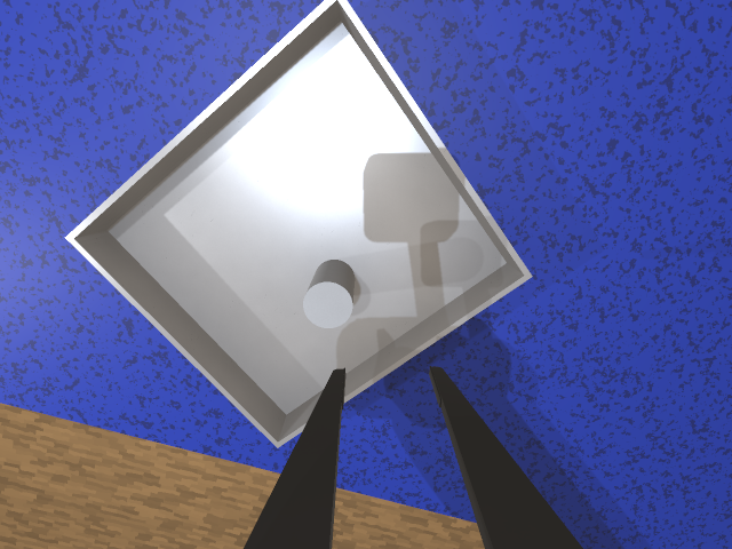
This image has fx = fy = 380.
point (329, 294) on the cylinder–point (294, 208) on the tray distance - 0.071m
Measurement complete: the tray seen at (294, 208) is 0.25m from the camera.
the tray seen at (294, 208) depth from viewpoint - 0.25m
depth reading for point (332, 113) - 0.234m
